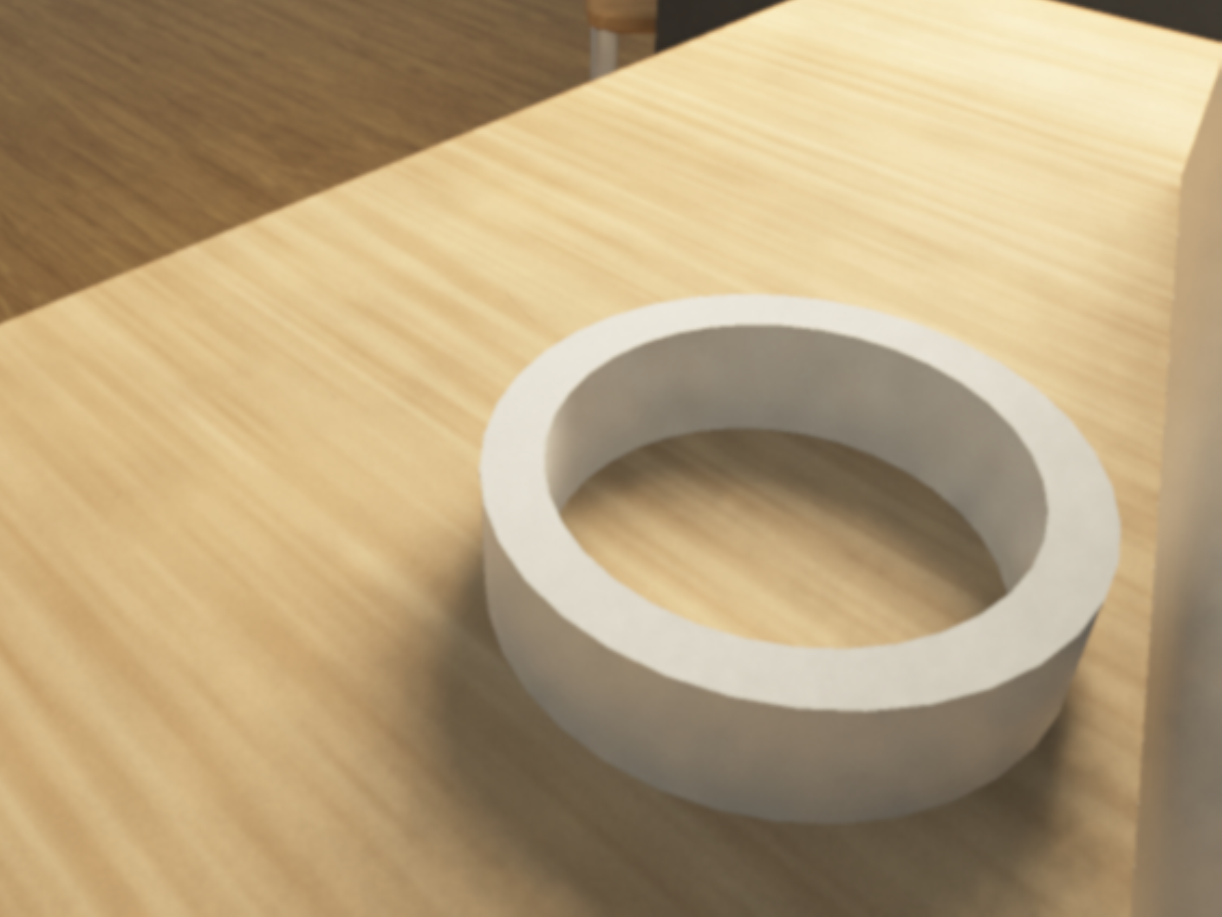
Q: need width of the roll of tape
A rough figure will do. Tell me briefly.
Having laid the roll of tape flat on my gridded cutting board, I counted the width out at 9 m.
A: That 9 m doesn't fit this picture. I'd estimate 9 centimetres.
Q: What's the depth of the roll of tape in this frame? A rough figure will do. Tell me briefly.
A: The depth is 15 centimetres.
